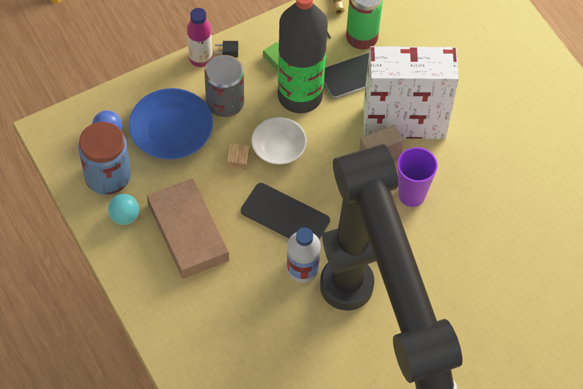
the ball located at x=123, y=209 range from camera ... 2.66 m
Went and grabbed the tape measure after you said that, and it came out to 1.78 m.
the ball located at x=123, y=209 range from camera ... 1.78 m
